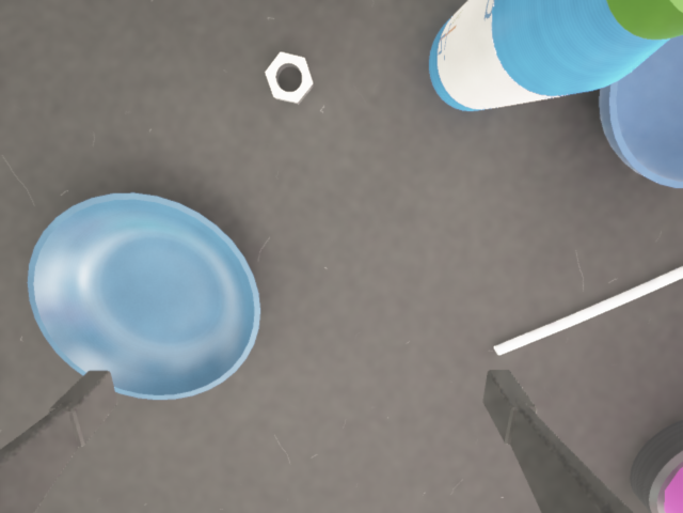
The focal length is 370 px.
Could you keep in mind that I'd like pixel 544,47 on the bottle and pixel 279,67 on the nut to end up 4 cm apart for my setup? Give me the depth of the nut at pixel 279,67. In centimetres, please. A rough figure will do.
Depth: 17 cm.
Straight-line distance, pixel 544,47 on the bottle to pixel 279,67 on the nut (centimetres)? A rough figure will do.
approx 12 cm
